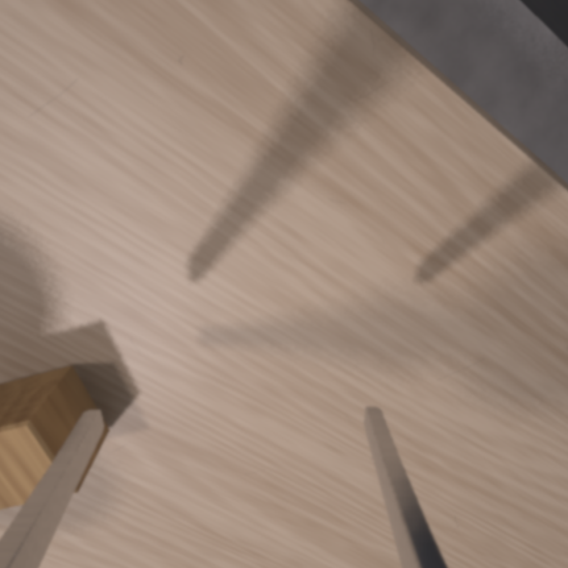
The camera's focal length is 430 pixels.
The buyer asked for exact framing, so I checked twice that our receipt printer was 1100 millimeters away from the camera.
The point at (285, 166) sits 124 millimeters from the camera.
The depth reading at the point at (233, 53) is 113 millimeters.
